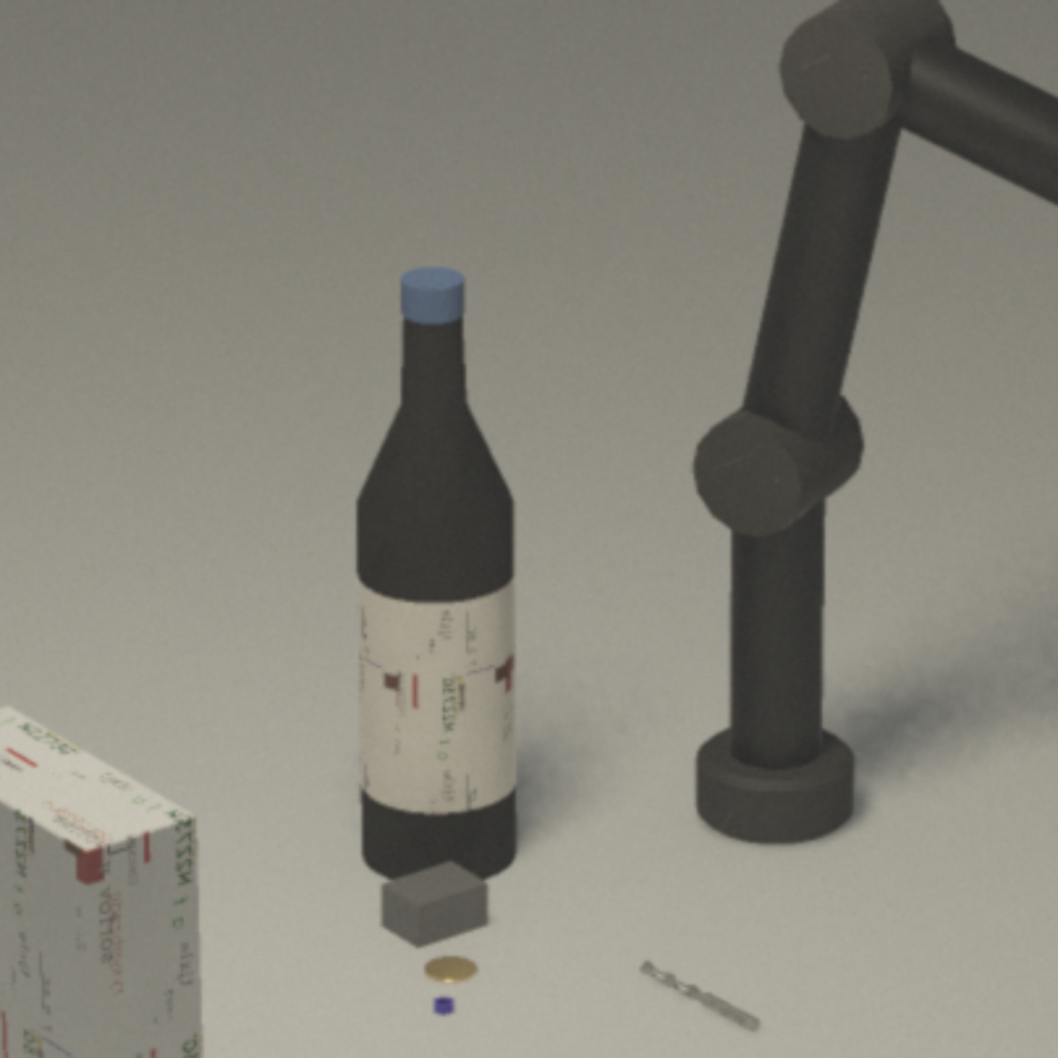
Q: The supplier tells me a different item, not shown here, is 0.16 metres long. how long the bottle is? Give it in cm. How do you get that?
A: Distance ≈ 330.5 cm
Opposite edges: (436, 268), (436, 865)
Apparent size = 865 - 268 = 597 px
Focal length ≈ 6930 px
Physical size = distance × apparent size / focal length = 330.5 × 597 / 6930 = 28.5 cm
